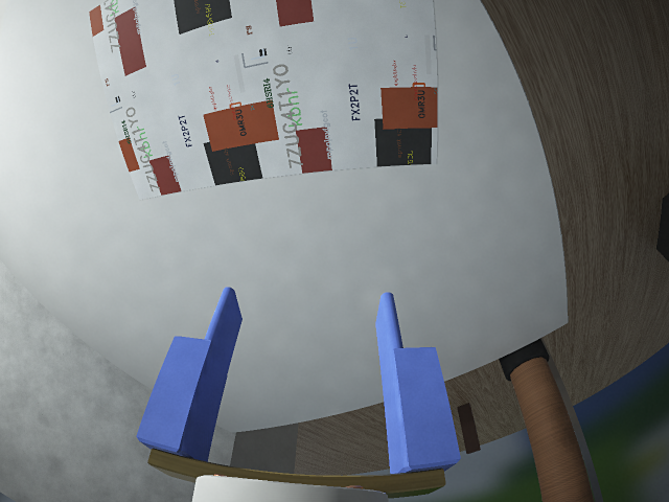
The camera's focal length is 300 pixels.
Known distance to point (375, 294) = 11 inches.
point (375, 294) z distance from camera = 11 inches
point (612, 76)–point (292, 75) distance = 45 inches
